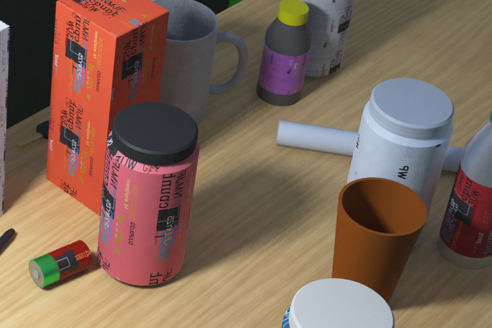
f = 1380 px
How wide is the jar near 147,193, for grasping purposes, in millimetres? 76
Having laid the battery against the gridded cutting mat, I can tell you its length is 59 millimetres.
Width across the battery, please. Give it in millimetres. 27
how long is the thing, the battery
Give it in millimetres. 59
